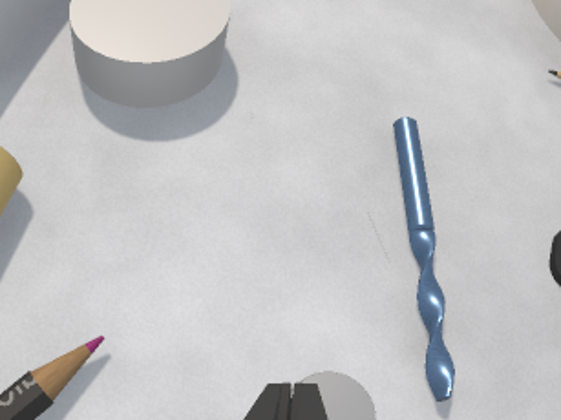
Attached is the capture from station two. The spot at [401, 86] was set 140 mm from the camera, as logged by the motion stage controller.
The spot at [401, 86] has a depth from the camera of 140 mm.
